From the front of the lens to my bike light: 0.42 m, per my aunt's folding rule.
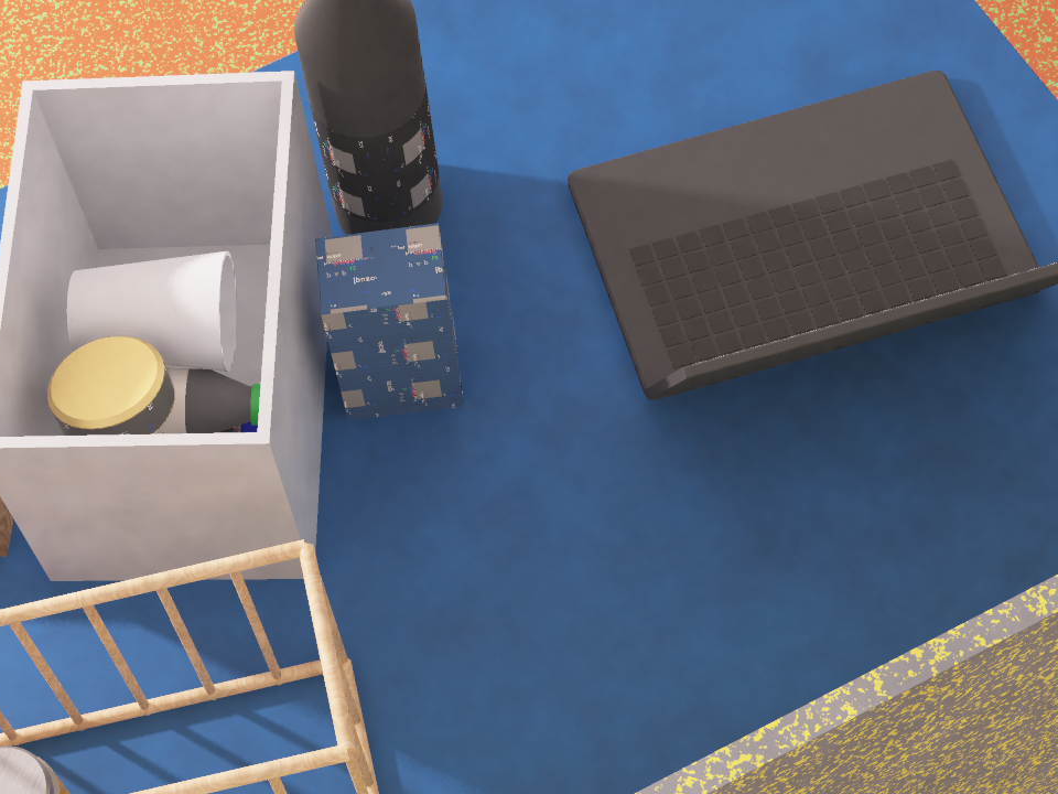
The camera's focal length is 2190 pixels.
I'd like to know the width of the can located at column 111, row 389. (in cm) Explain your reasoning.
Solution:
Depth ≈ 152.4 cm
Edges: (47, 387), (172, 384)
Apparent size = √((172 − 47)² + (387 − 384)²) = 125 px
Physical size = depth × apparent size / focal length = 152.4 × 125 / 2190 = 8.7 cm
